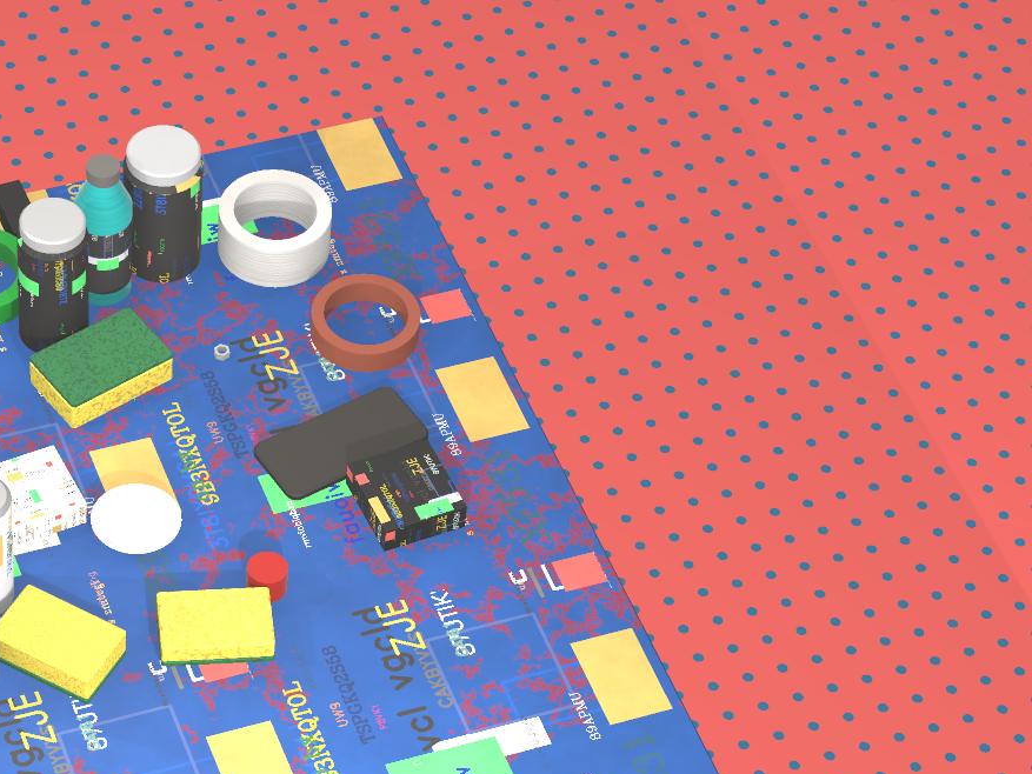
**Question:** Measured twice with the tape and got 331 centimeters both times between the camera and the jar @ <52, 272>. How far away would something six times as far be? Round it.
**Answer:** 1986 centimeters.

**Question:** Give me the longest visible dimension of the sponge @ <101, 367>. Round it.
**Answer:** Approximately 11 centimeters.

